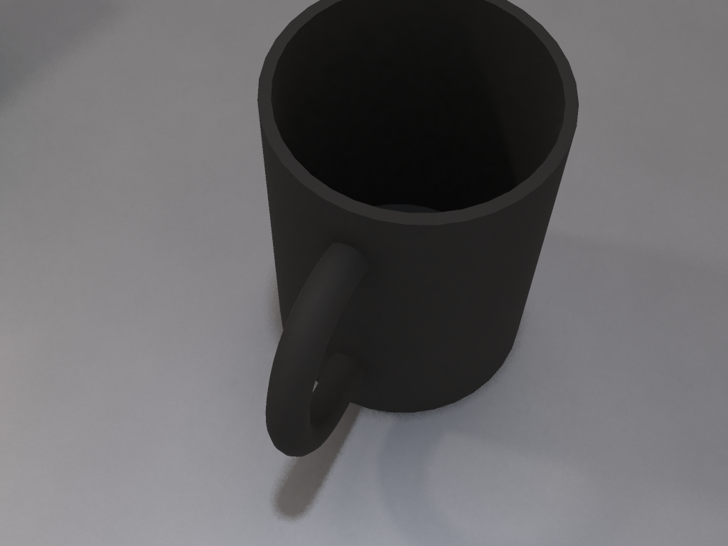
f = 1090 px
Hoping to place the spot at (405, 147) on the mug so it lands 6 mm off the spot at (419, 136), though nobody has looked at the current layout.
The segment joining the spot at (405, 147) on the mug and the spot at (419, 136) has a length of 7 mm.
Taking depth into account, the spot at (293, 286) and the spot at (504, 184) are 69 mm apart.
